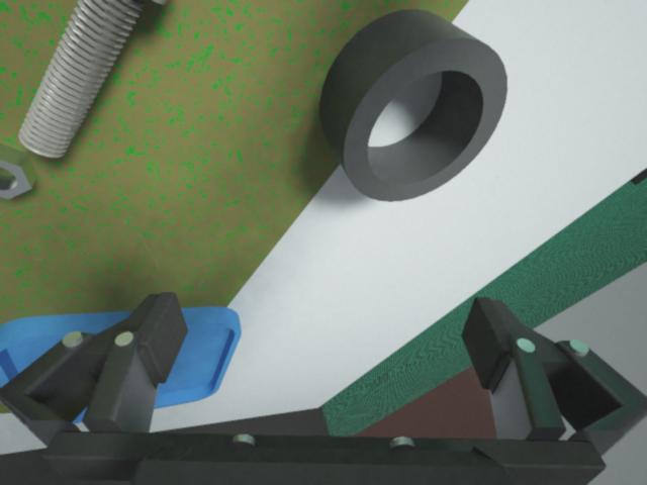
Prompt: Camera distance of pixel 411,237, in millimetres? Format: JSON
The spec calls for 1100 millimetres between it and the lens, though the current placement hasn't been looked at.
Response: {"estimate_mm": 371}

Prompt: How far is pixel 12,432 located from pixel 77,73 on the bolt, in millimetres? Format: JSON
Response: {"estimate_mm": 512}

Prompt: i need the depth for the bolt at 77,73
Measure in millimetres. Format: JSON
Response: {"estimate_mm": 146}

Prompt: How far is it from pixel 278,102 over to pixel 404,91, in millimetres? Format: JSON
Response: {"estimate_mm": 90}

